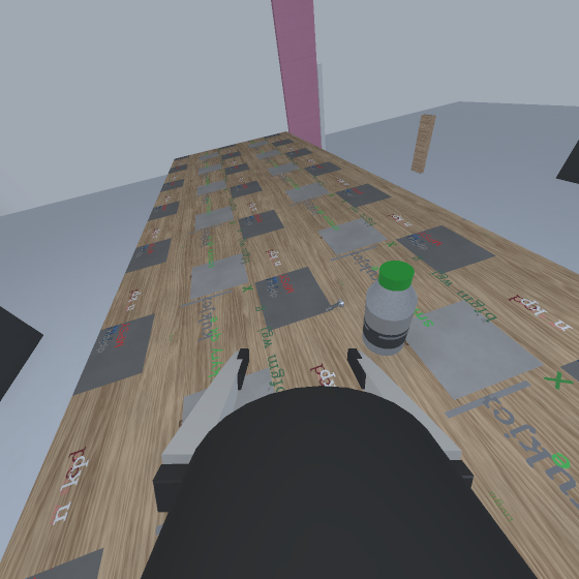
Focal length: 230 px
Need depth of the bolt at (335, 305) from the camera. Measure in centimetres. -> 33.2 cm
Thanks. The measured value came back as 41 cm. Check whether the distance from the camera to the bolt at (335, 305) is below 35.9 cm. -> no
